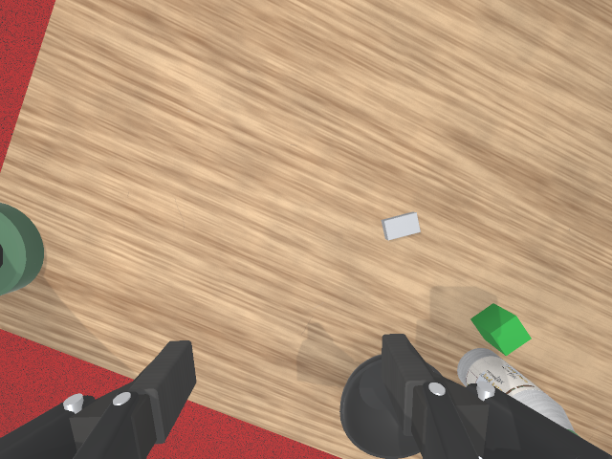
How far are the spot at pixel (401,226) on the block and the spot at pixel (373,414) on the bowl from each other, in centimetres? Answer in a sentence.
My estimate is 20.5 cm.

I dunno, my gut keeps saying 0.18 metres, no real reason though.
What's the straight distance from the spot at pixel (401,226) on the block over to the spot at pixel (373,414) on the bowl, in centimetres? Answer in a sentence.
It comes to 20.5 cm.

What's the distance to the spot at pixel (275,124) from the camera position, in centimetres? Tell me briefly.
About 24.6 cm.

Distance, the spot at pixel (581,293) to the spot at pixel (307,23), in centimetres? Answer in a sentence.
The distance is about 38.9 cm.

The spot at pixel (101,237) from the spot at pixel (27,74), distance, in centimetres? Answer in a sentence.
My estimate is 117.6 cm.

